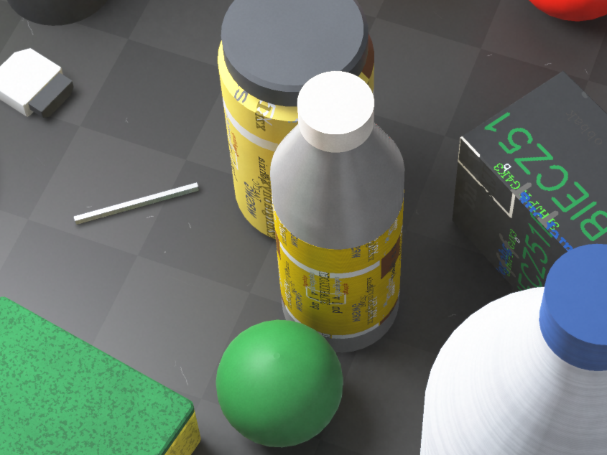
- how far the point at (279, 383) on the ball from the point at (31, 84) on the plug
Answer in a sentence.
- From the point at (279, 383) on the ball to the point at (31, 84) on the plug it is 23.4 cm.
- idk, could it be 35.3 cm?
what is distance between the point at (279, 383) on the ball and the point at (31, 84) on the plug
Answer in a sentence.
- Taking depth into account, the point at (279, 383) on the ball and the point at (31, 84) on the plug are 23.4 cm apart.
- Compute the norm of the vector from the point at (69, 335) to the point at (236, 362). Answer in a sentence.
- As the crow flies, the point at (69, 335) to the point at (236, 362) is 7.9 cm.
